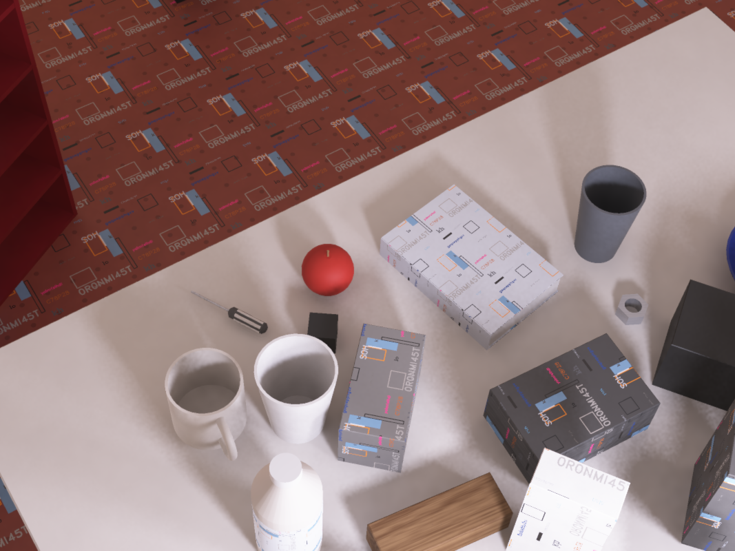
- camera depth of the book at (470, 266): 138.3 centimeters
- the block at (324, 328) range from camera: 132.8 centimeters
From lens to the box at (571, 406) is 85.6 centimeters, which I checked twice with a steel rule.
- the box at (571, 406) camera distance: 85.6 centimeters
